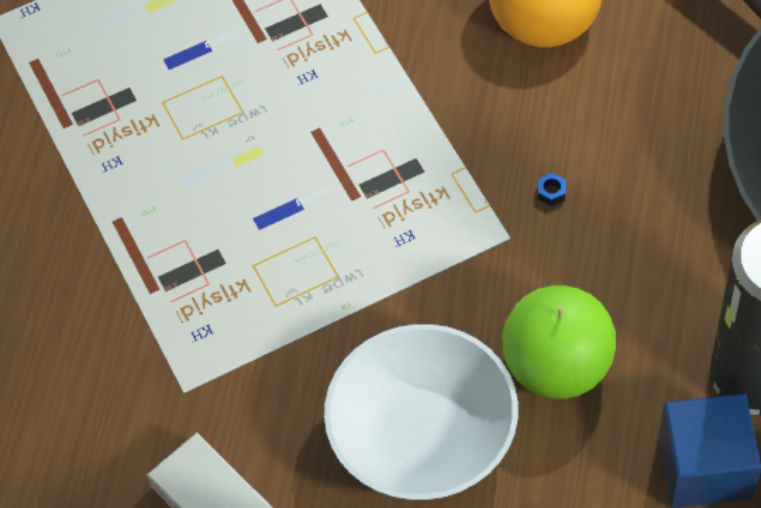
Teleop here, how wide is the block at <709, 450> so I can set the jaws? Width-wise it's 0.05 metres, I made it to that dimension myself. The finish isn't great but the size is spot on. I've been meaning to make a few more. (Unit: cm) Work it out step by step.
True size = 5.0 cm (from the question)
There's nothing to calculate: the width is 5.0 cm.
